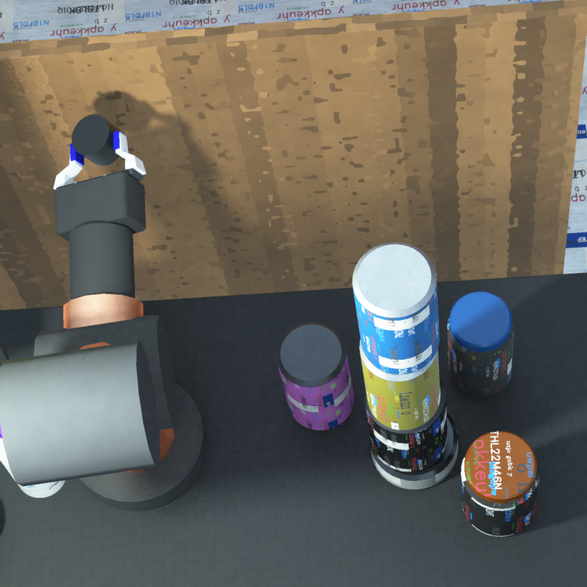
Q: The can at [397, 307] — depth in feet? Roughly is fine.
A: 4
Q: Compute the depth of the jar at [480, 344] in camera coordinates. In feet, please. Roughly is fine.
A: 5
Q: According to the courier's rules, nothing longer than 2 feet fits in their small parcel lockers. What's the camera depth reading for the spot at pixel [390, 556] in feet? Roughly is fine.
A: 5
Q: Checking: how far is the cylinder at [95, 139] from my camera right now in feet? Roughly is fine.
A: 6
